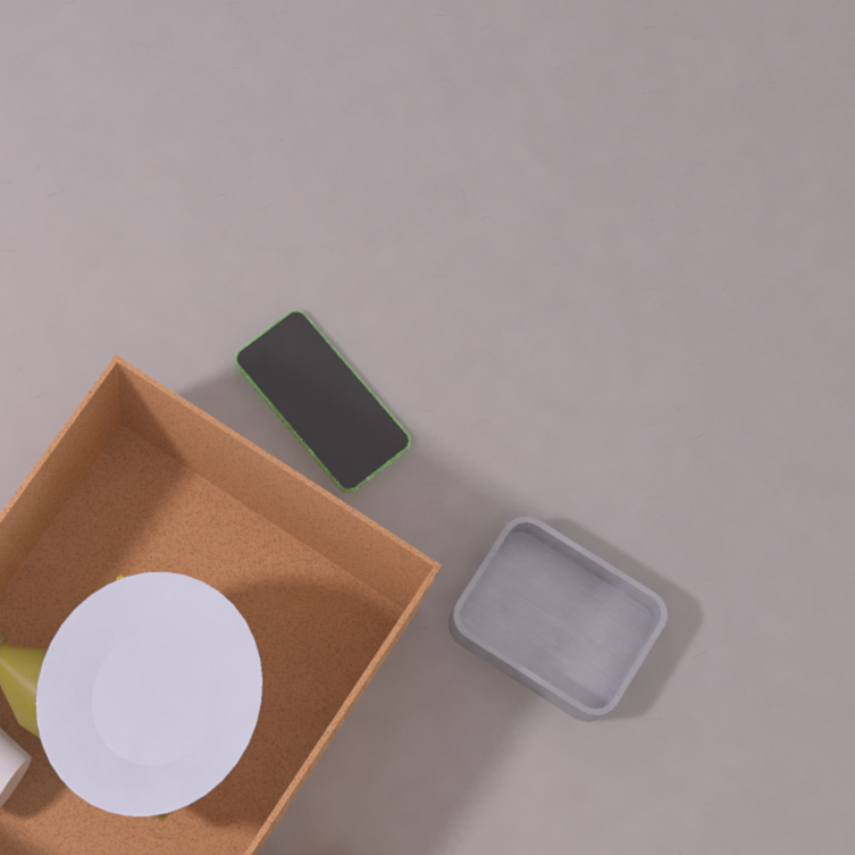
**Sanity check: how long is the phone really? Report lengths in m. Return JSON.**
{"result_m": 0.16}

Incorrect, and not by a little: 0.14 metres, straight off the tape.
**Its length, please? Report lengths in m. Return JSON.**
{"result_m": 0.14}

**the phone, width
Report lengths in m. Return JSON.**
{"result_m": 0.07}

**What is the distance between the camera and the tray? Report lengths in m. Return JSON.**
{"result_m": 1.56}

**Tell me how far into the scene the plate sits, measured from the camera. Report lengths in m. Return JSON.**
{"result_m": 1.43}

